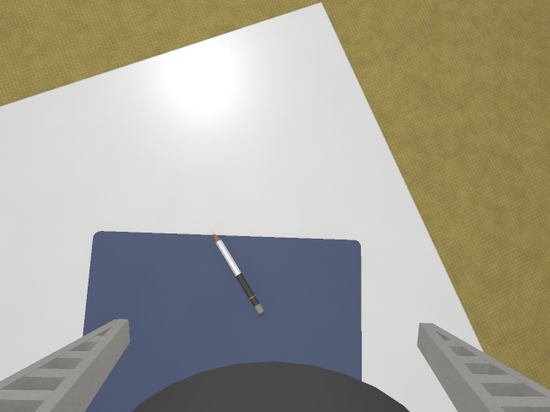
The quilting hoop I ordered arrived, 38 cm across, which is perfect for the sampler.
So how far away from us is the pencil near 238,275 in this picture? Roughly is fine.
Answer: 40 cm
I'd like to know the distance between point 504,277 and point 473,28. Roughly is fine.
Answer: 99 cm
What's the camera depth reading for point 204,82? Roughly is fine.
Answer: 43 cm
